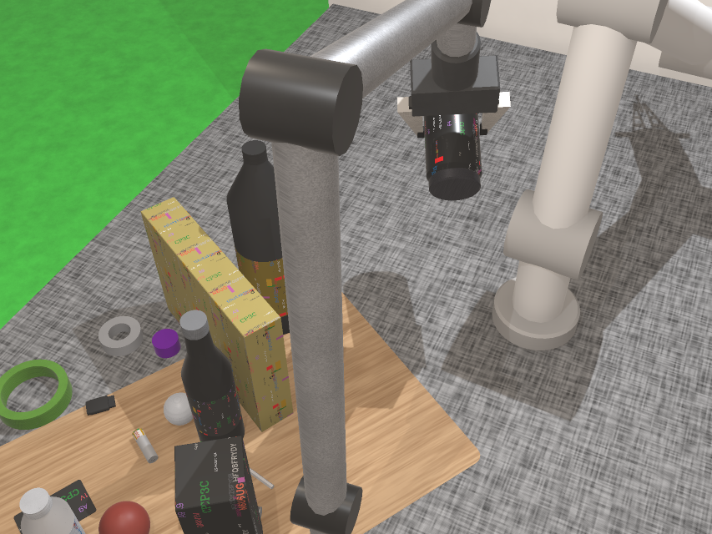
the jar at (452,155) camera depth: 0.942 meters
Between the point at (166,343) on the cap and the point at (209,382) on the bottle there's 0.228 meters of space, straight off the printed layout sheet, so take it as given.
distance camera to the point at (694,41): 0.988 meters
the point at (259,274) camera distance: 1.065 meters
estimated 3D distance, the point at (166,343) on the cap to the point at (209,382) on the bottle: 0.228 meters
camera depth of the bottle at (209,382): 0.919 meters
